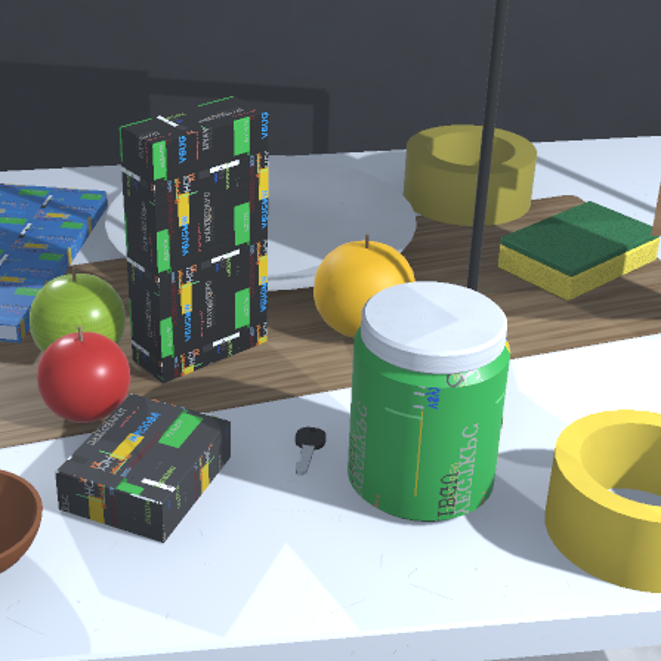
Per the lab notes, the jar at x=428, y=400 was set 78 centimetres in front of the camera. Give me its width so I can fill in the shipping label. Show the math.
Distance = 78.0 cm (your figure)
Endpoints: (350, 397), (503, 405)
Apparent size = √((503 - 350)² + (405 - 397)²) = 153 px
Focal length ≈ 1210 px
Actual size = distance · apparent size / focal length = 78.0 · 153 / 1210 = 9.9 cm
